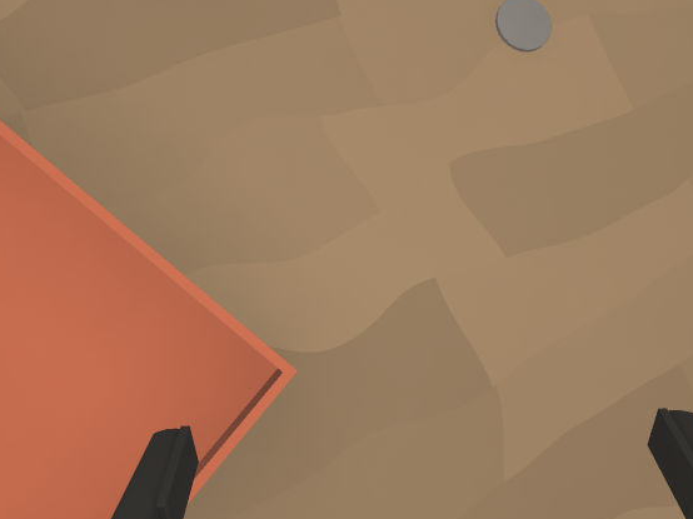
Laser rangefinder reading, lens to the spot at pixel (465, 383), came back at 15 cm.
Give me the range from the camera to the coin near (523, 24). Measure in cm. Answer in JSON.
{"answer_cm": 16.3}
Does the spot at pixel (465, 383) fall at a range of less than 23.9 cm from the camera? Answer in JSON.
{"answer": true}
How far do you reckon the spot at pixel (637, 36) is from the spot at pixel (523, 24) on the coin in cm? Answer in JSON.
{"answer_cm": 3.7}
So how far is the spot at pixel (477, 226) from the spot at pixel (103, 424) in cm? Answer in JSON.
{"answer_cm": 10}
